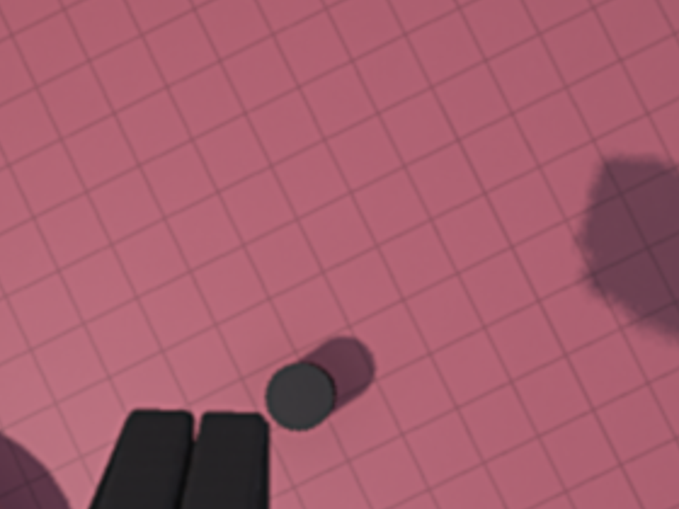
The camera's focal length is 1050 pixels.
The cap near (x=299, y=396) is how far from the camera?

313 millimetres.

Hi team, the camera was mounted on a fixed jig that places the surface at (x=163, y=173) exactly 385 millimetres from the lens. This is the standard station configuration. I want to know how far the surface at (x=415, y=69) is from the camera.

386 millimetres.

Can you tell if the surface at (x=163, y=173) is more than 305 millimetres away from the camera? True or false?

True.

